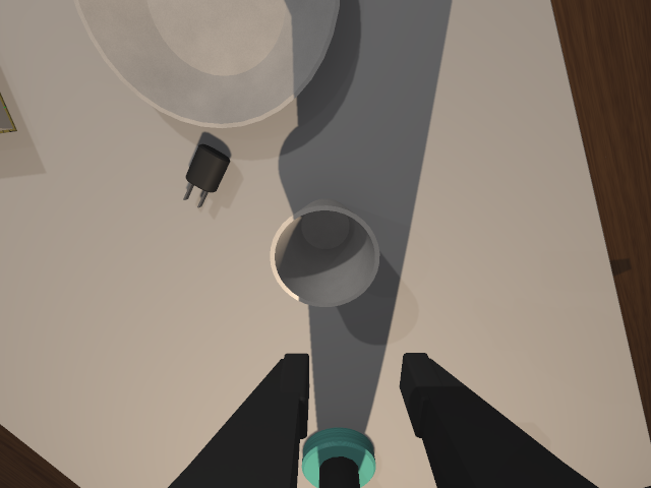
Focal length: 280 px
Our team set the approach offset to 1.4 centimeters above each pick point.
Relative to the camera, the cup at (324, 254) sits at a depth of 25.1 centimeters.
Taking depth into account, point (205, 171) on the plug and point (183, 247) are 8.4 centimeters apart.
